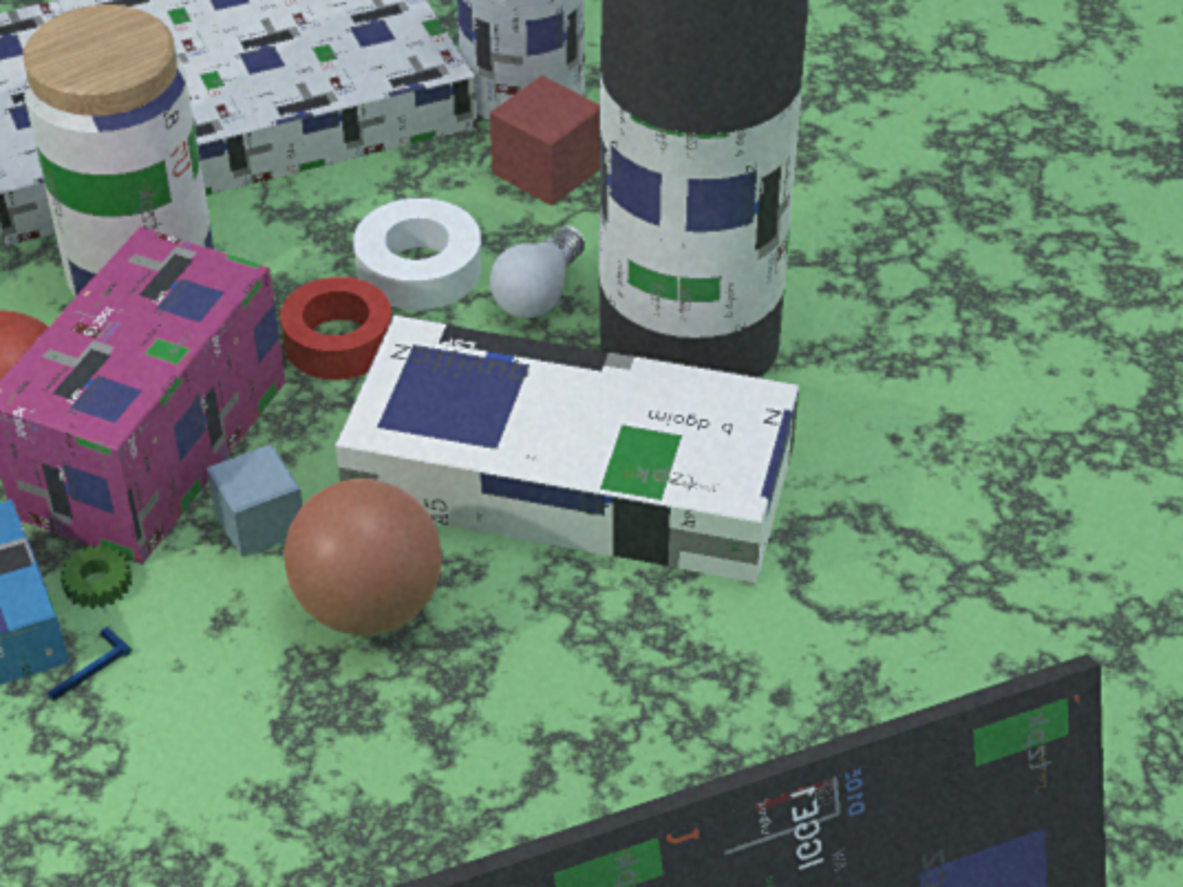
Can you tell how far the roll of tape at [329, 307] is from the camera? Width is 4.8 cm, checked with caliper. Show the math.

Real span = 4.8 cm, as given
Edge pixels: (283, 327), (387, 327)
Span in the image = 387 - 283 = 104 px
Focal length ~ 2290 px
Distance from the camera = focal length * real span / span in the image = 2290 * 4.8 / 104 = 105.7 cm
